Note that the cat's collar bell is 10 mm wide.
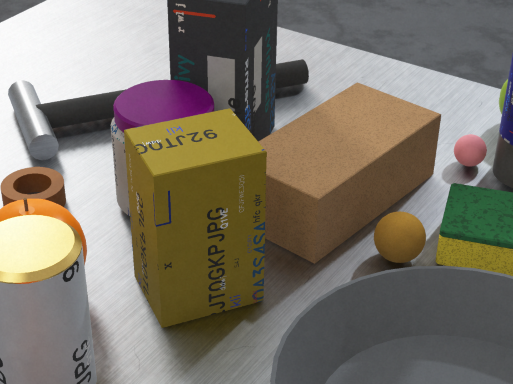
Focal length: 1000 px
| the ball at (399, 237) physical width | 38 mm |
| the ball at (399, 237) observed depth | 758 mm |
